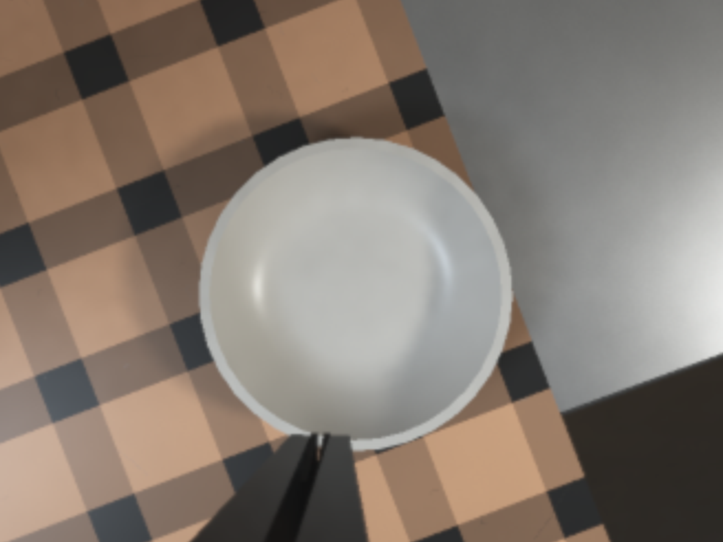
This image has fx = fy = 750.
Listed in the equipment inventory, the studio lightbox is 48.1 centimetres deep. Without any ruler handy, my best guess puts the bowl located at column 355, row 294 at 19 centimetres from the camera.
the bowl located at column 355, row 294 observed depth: 23.2 centimetres
